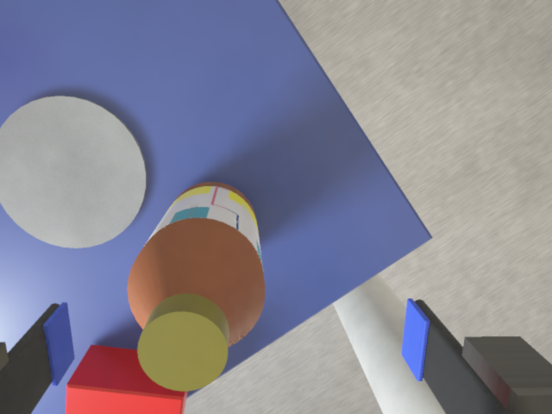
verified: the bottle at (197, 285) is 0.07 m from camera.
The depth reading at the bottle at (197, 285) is 0.07 m.
